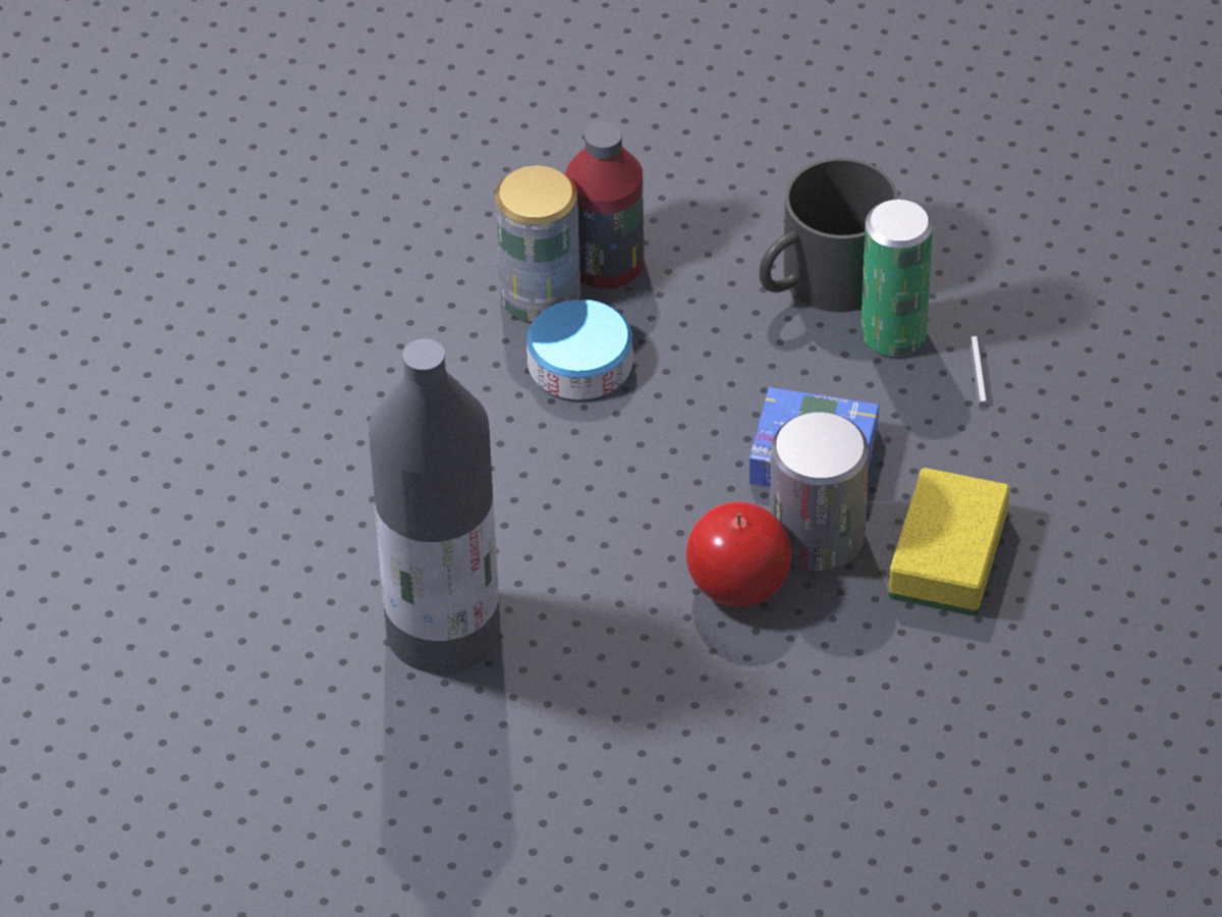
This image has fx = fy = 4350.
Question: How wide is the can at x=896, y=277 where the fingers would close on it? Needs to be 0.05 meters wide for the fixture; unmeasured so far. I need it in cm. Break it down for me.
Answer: Distance from the camera ≈ 345.8 cm
Edges: (863, 276), (928, 279)
Size in pixels = sqrt((928 - 863)^2 + (279 - 276)^2) = 65 px
Physical size = distance from the camera * size in pixels / focal length = 345.8 * 65 / 4350 = 5.2 cm
